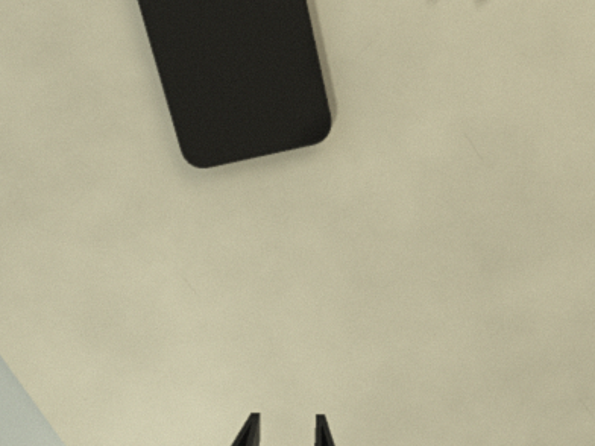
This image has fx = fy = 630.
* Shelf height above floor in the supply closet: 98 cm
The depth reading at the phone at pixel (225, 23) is 28 cm.
